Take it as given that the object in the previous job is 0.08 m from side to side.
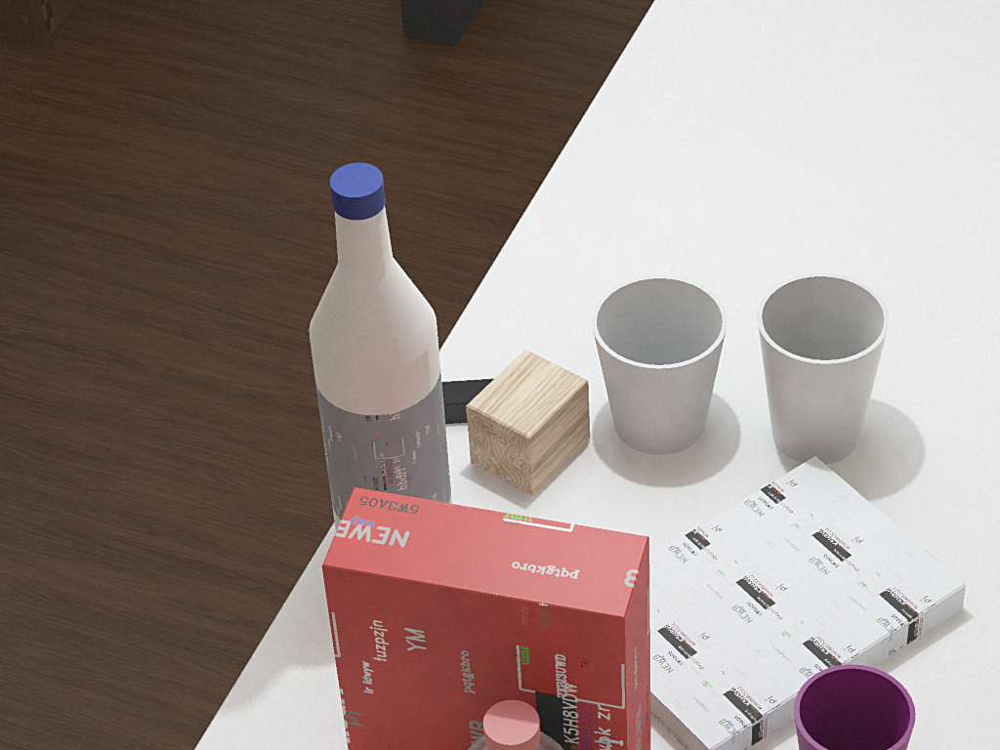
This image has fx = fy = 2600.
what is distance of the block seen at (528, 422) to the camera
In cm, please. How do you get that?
Real size ≈ 8.7 cm
Opposite edges: (482, 468), (574, 374)
Apparent size = √((574 − 482)² + (468 − 374)²) = 132 px
Distance = focal length × real size / apparent size = 2600 × 8.7 / 132 = 171.4 cm
